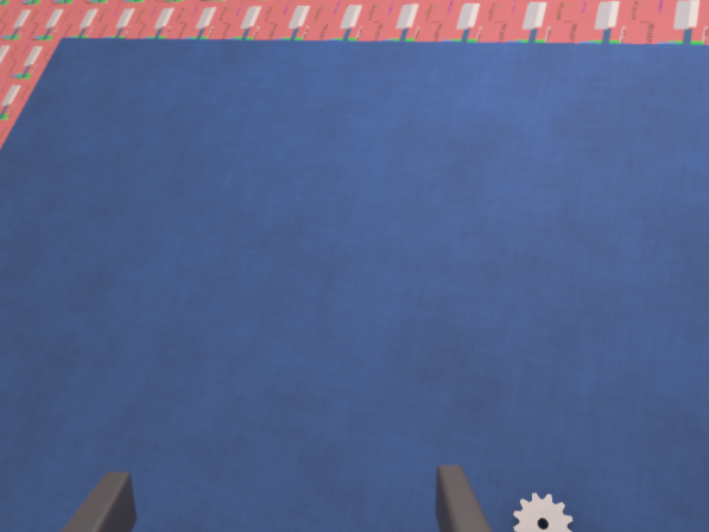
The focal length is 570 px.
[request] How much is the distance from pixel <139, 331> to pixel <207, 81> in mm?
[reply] 291 millimetres
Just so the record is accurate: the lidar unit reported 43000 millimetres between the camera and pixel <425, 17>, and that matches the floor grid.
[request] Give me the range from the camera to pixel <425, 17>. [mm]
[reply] Roughly 1442 millimetres. The 43000 millimetres figure must have the wrong number or unit.
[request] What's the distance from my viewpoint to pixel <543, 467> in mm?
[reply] 390 millimetres
